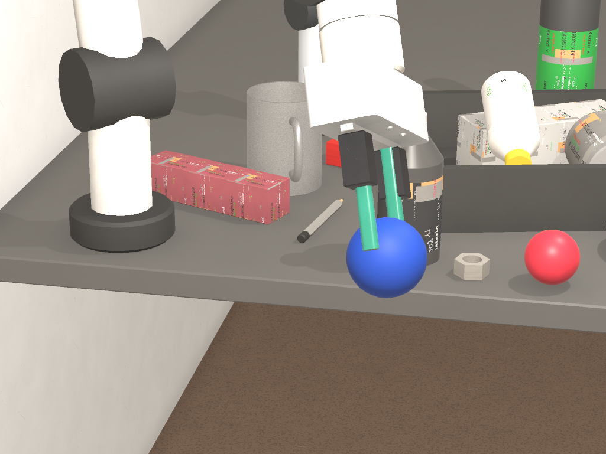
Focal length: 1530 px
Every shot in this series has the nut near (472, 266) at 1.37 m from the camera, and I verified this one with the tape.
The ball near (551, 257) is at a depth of 1.34 m.
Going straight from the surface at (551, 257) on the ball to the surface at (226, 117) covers 0.59 m.
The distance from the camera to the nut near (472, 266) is 1.37 m.
